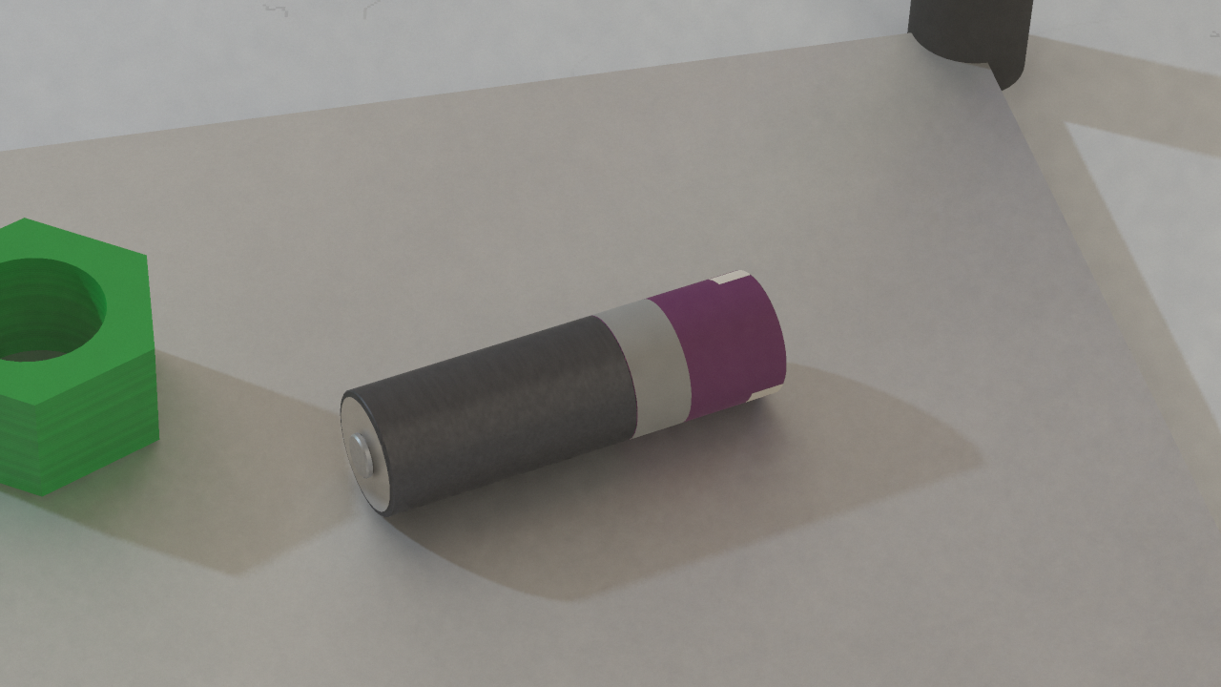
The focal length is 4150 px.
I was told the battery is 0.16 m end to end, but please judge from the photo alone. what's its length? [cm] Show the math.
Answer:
Distance ≈ 66.0 cm
Edge pixels: (349, 459), (779, 326)
Size in the image = √((779 − 349)² + (459 − 326)²) = 450 px
True size = distance × size in the image ÷ focal length = 66.0 × 450 ÷ 4150 = 7.2 cm
